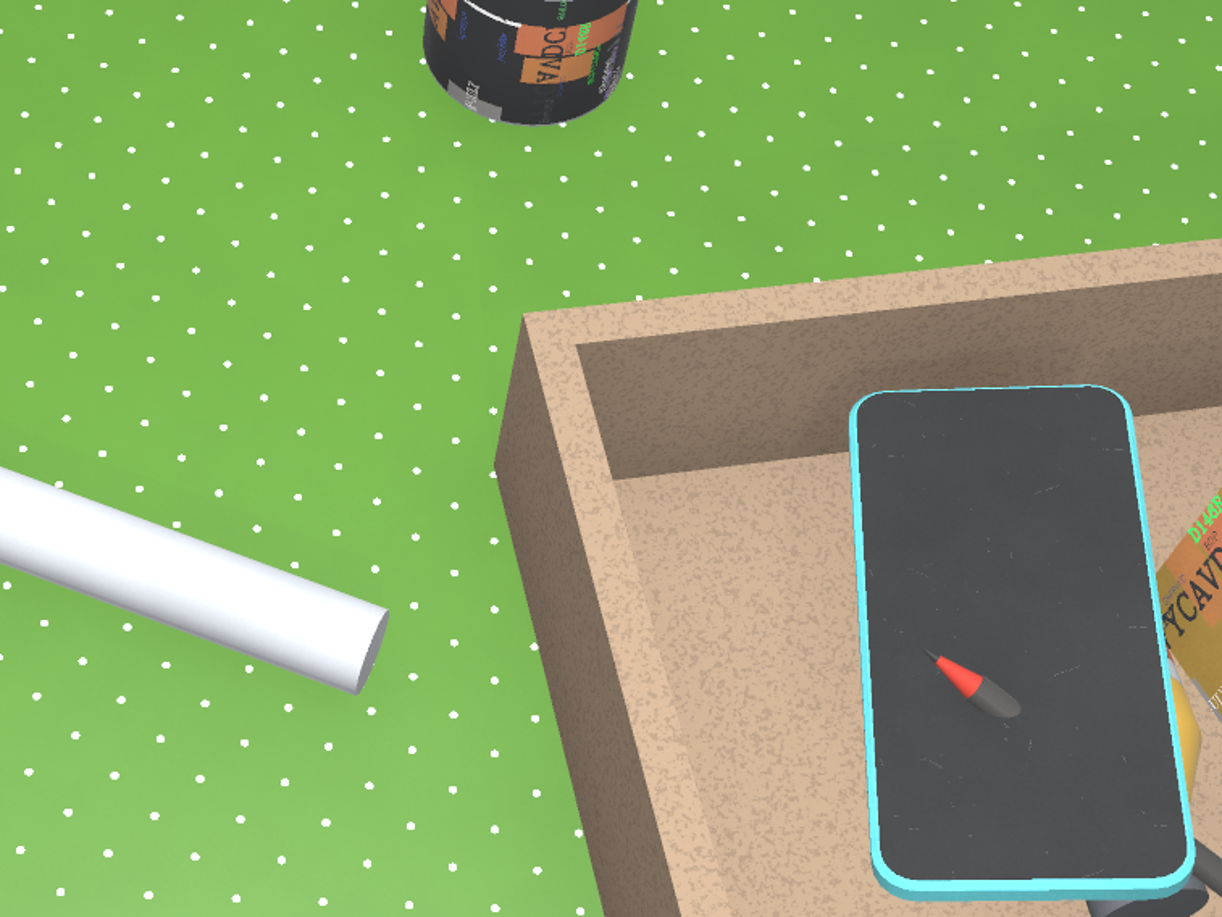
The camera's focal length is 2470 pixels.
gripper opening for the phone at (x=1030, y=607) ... 0.075 metres
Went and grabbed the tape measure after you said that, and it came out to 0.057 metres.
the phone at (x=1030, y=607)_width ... 0.057 metres
